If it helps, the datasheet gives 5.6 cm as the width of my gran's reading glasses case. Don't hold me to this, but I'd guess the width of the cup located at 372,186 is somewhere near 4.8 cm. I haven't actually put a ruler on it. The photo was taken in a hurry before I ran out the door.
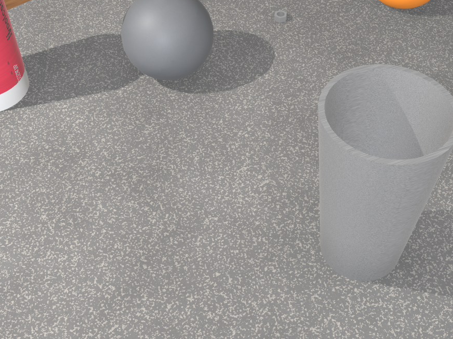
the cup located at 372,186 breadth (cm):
5.8
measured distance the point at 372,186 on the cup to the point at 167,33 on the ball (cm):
20.1
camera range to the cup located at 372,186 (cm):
30.6
